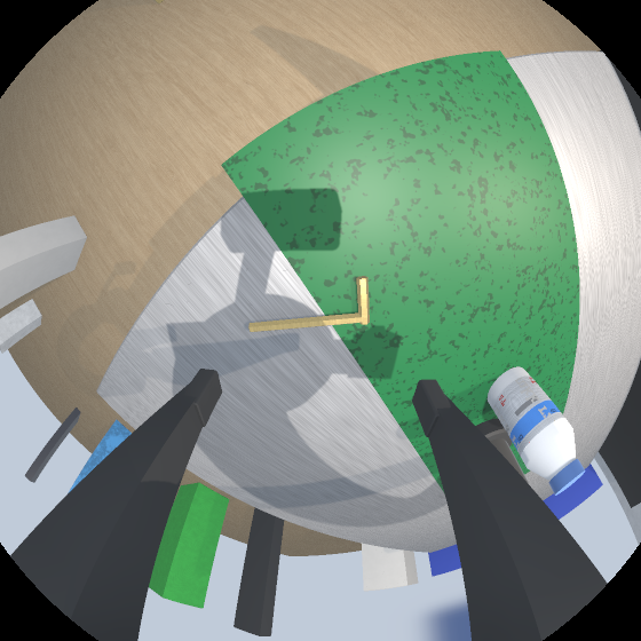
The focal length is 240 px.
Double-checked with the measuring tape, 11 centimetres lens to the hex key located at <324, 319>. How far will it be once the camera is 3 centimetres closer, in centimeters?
8 centimetres
